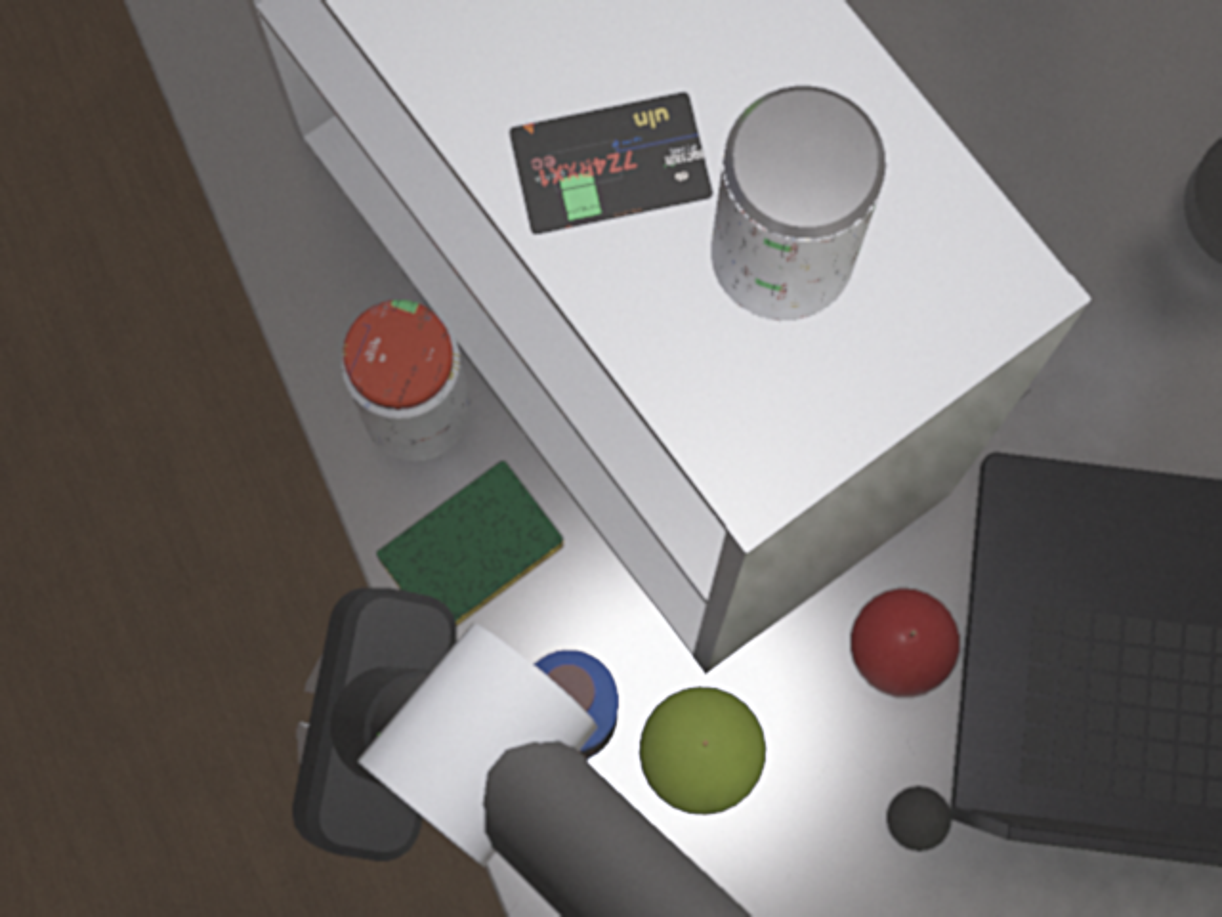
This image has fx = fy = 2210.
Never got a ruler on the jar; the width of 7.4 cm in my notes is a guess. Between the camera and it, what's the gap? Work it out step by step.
True span ≈ 6.7 cm
Opposite edges: (354, 397), (461, 362)
Span in the image = √((461 − 354)² + (397 − 362)²) = 113 px
Depth = focal length × true span ÷ span in the image = 2210 × 6.7 ÷ 113 = 131.0 cm
